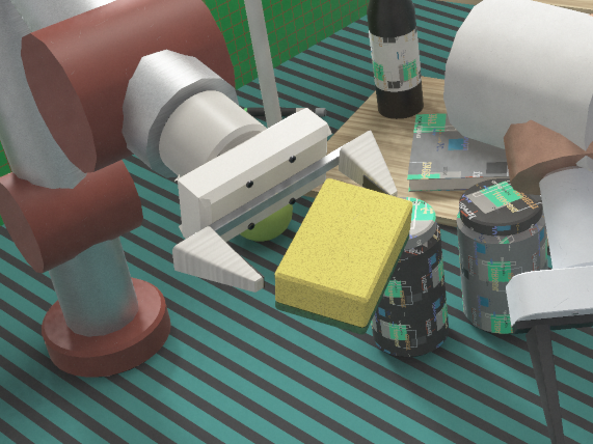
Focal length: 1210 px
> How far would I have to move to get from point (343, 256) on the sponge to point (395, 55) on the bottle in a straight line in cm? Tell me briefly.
I get 84.2 centimetres.
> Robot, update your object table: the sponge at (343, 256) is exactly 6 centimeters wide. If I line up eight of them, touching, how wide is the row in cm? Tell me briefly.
Going by the figure you gave, it's 48 centimetres.
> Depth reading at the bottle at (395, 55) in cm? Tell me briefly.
147.4 centimetres from the camera.
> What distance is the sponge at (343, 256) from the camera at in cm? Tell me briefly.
The camera is 68.8 centimetres from the sponge at (343, 256).
